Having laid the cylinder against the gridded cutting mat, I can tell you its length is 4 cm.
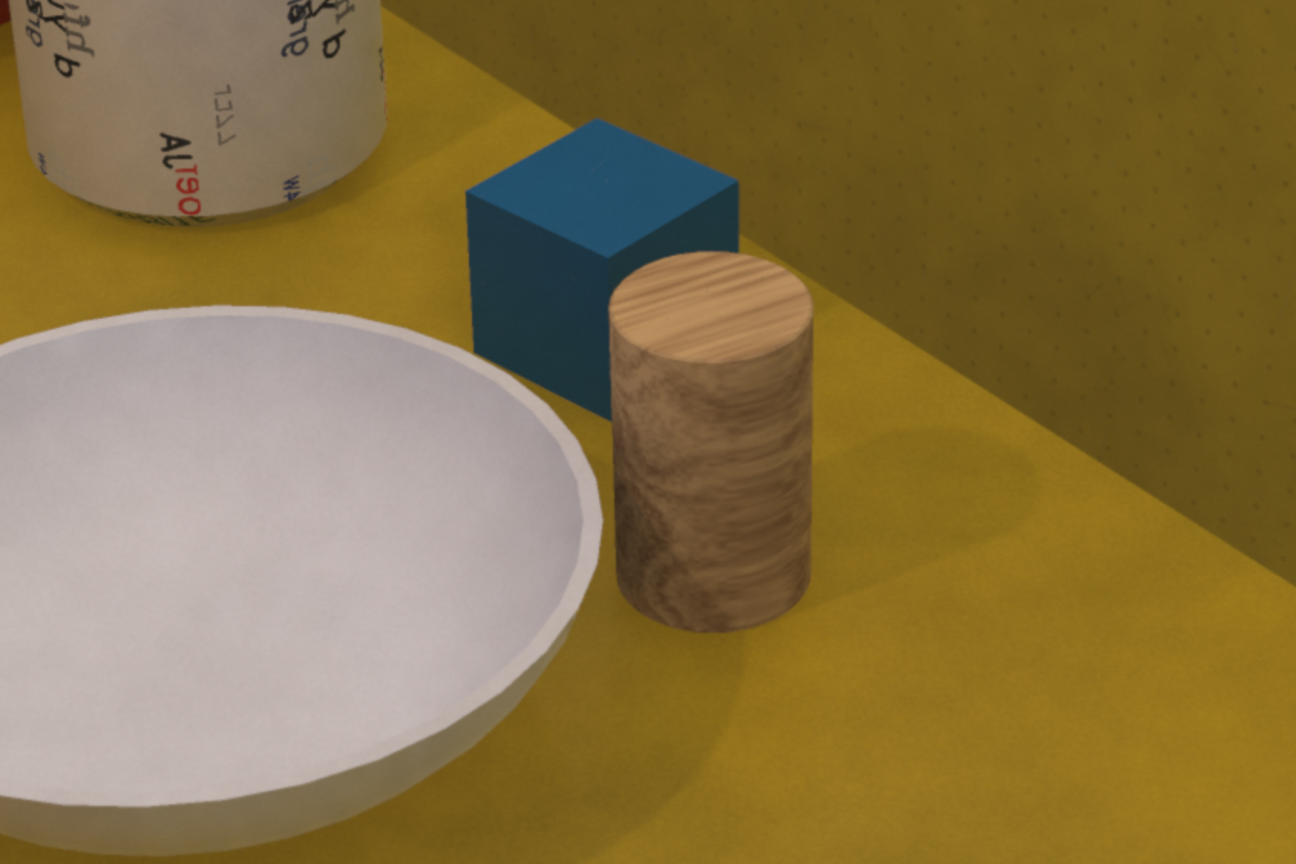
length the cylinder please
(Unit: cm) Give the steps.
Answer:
True span ≈ 4.0 cm (as stated)
Answer: 4.0 cm
